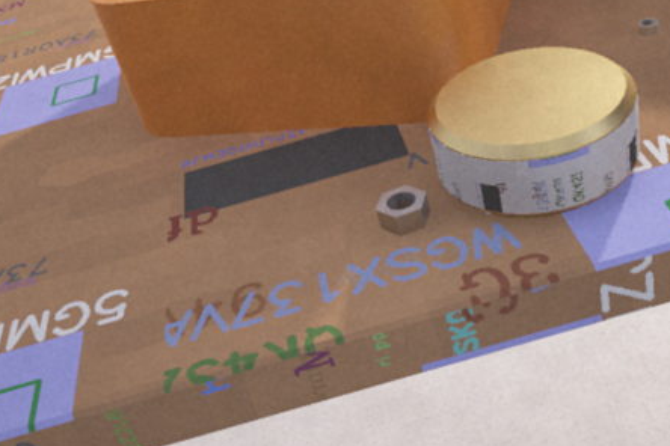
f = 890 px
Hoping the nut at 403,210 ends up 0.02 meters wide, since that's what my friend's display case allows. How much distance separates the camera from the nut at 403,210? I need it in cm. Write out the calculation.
True size ≈ 2.0 cm
Opposite edges: (379, 217), (427, 204)
Size in pixels = √((427 - 379)² + (217 - 204)²) = 50 px
Distance from the camera = focal length × true size / size in pixels = 890 × 2.0 / 50 = 35.6 cm
